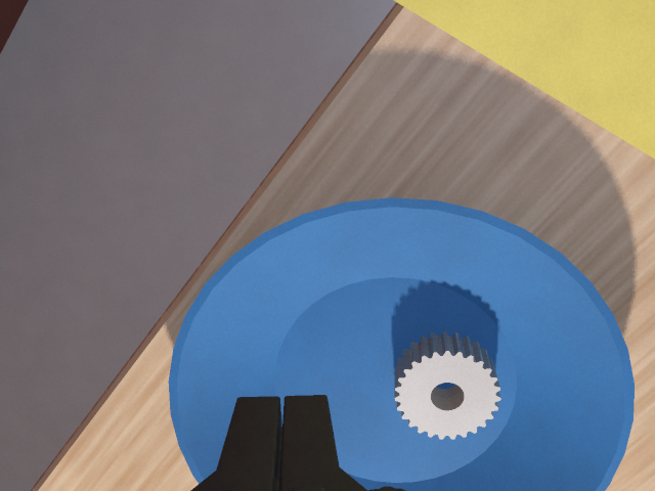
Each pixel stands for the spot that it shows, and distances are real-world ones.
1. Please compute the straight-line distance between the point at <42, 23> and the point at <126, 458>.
Somewhere around 74.1 centimetres.
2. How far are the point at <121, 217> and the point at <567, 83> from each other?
My estimate is 82.4 centimetres.
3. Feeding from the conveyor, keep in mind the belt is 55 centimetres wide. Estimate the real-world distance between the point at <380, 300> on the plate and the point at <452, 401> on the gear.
That's roughly 4.5 centimetres.
